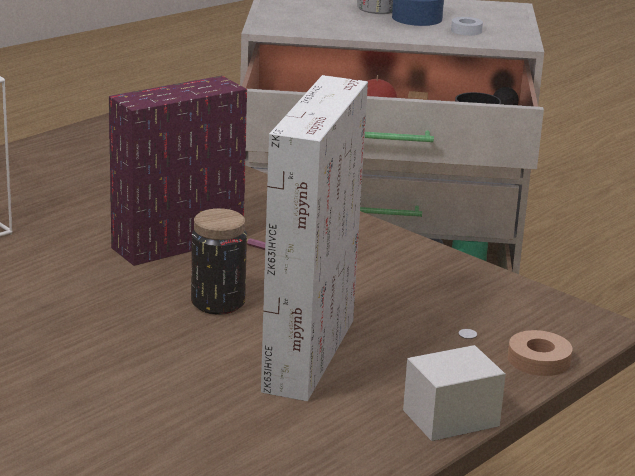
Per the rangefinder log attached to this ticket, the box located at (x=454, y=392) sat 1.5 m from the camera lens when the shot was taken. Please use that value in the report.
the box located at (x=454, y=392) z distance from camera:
1.5 m.
